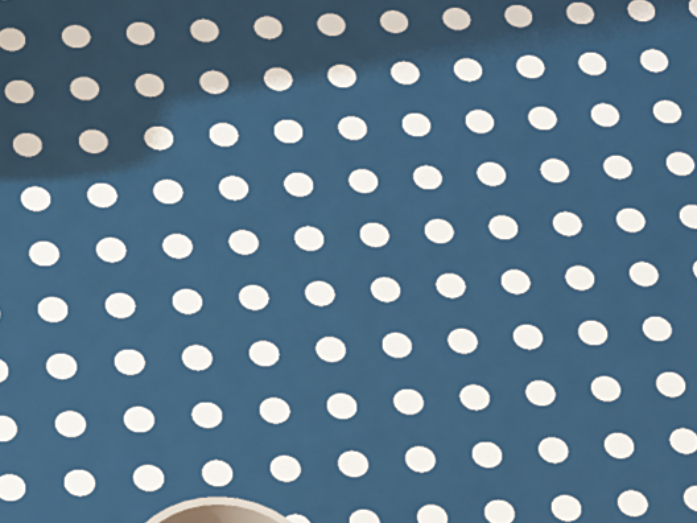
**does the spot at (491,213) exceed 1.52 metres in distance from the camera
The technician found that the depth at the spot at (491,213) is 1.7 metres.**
Yes

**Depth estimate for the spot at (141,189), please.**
1.68 metres.

